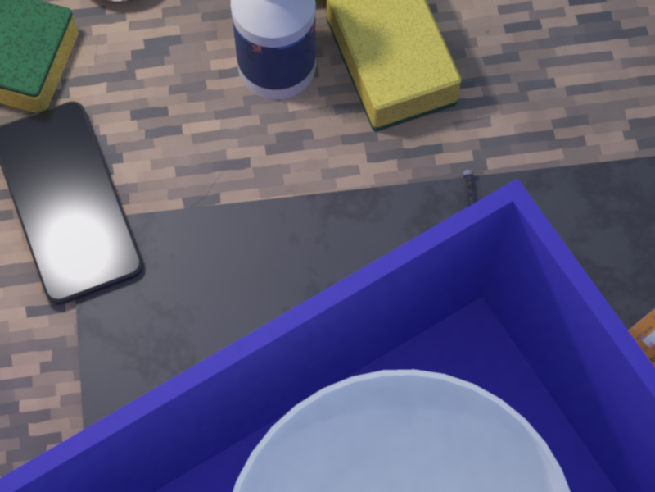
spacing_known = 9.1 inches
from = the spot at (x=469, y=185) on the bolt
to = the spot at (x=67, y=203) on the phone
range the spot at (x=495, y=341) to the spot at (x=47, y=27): 12.5 inches
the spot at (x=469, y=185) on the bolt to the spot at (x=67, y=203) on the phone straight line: 9.1 inches
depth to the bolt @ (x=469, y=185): 31.8 inches
